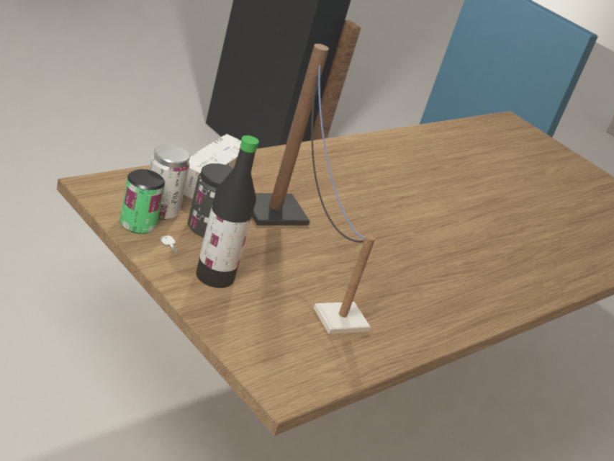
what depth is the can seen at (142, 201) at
The camera is 1.75 metres from the can seen at (142, 201).
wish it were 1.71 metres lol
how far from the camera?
Depth: 1.75 metres.
